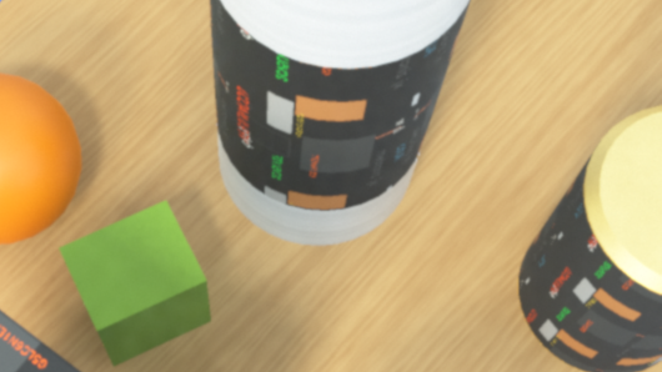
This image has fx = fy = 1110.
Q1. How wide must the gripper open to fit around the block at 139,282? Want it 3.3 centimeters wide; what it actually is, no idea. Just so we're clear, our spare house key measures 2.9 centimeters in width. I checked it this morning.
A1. Roughly 4.5 centimeters.

